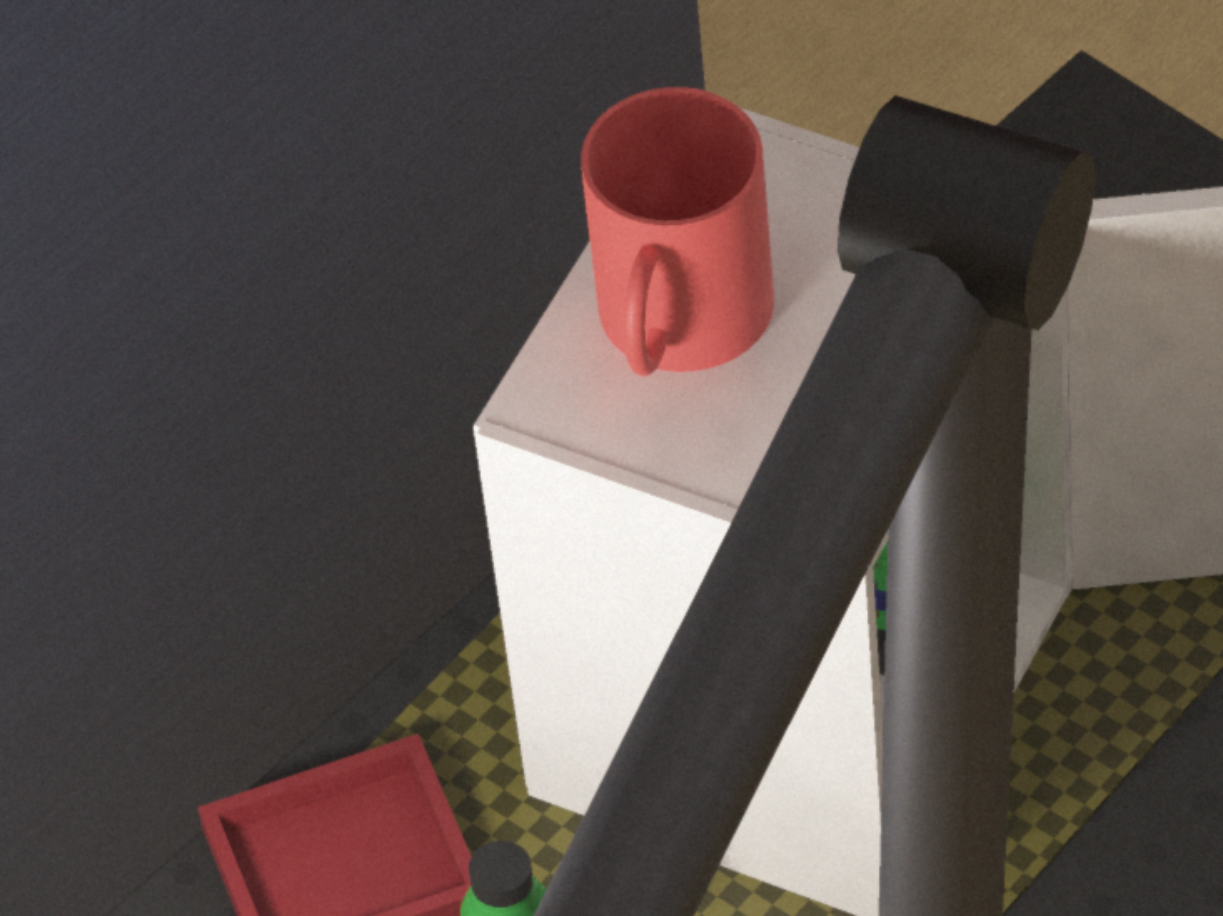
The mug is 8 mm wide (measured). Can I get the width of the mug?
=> 8 mm can't be right. It looks like about 8 centimeters.
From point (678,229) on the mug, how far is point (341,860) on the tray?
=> about 45 centimeters
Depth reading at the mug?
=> about 274 centimeters
